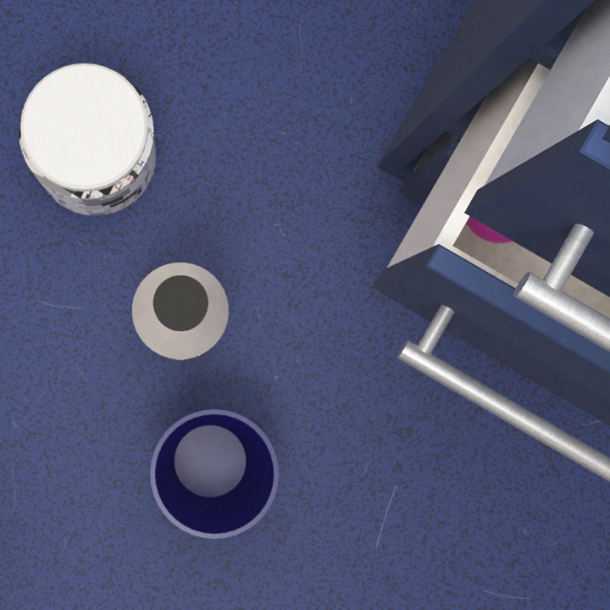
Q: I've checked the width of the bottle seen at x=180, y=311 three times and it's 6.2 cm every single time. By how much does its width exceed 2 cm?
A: 4.2 cm.
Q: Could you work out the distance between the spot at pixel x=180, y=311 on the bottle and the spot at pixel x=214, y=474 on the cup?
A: 26.9 cm.
